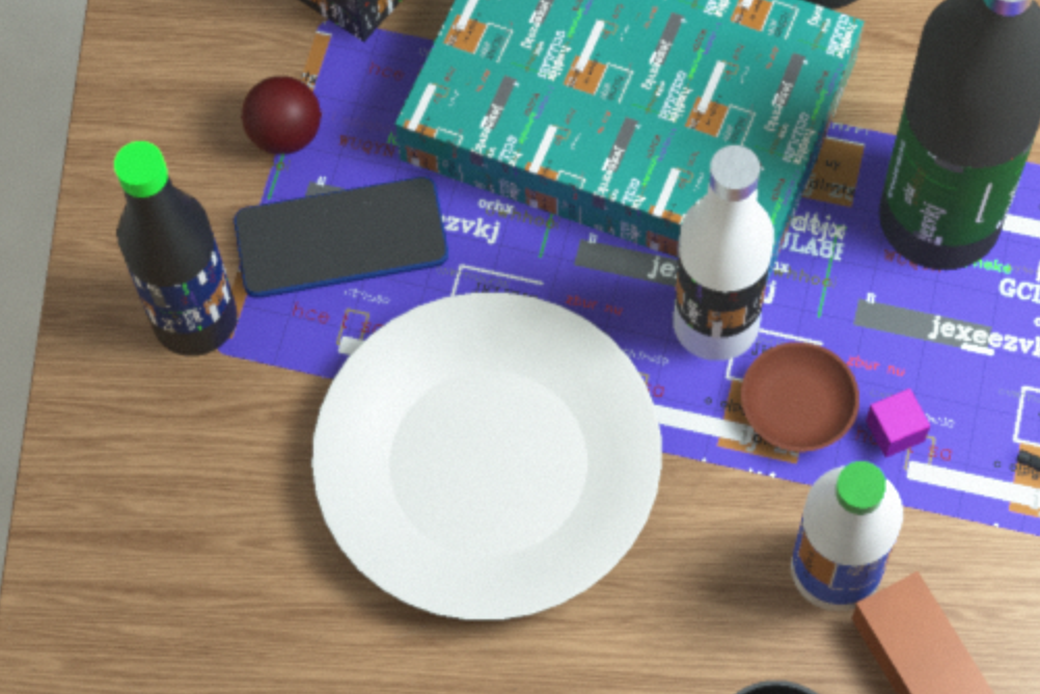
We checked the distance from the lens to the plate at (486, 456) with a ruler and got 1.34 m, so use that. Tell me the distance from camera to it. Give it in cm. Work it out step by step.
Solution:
Depth: about 134.0 cm, as given
Answer: 134.0 cm
